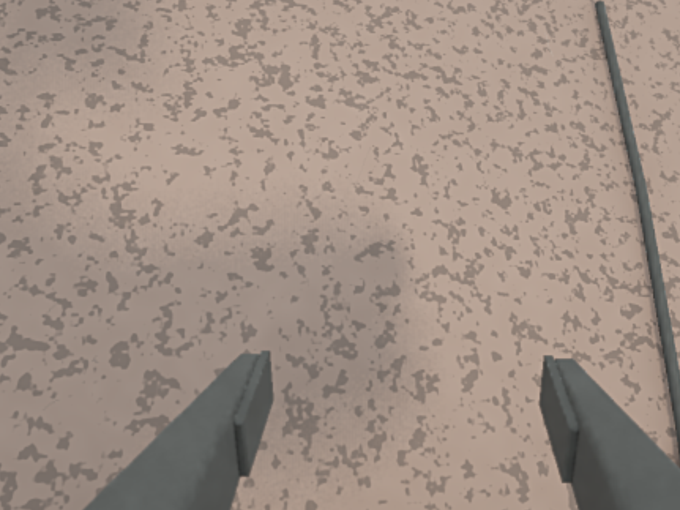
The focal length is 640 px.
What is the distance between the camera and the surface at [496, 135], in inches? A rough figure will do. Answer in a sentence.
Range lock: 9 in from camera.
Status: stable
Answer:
Seen from the camera, the surface at [496, 135] lies at a depth of 9 in.
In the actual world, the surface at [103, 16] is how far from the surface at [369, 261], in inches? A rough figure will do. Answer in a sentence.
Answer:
The direct distance between the surface at [103, 16] and the surface at [369, 261] works out to 5 in.
